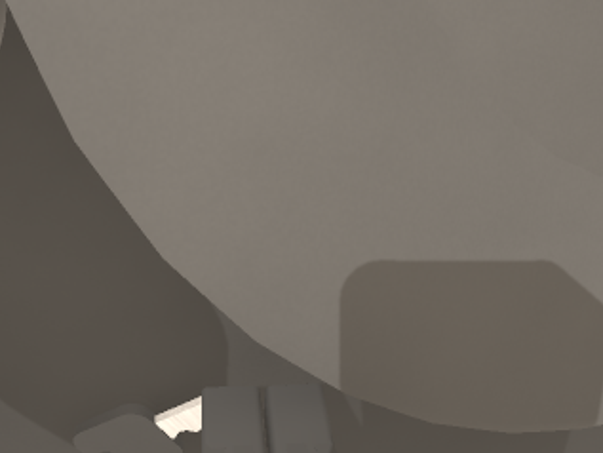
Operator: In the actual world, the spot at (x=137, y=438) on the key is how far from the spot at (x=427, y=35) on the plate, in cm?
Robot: ~10.4 cm
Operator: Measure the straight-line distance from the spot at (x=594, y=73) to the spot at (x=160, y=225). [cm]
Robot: I get 7.9 cm.
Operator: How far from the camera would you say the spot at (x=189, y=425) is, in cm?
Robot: I'd say 13.3 cm.
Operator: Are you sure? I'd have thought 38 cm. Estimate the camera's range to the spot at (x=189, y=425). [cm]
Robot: Its depth is about 13.3 cm.
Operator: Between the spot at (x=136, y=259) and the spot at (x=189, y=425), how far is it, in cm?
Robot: ~4.5 cm
